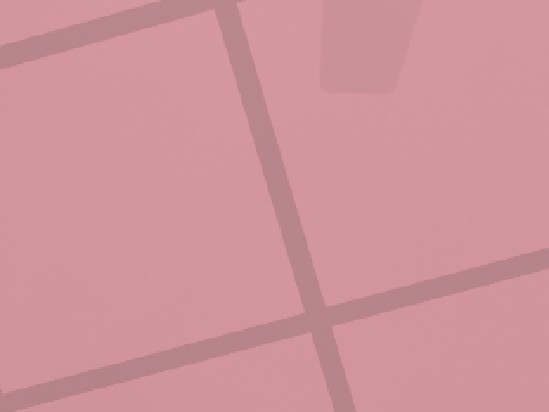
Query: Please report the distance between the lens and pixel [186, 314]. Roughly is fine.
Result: 17 cm.
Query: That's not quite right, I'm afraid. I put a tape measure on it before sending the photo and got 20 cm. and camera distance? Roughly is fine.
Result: 20 cm.
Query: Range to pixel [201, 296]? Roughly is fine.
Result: 20 cm.
